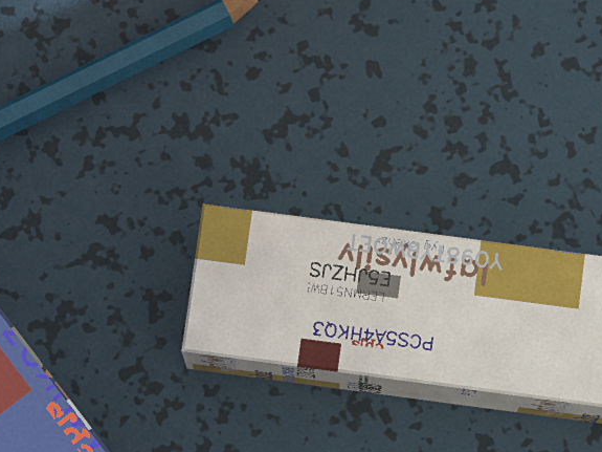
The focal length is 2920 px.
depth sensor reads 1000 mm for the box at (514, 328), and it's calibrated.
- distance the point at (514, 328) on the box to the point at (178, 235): 131 mm
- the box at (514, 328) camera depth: 1000 mm
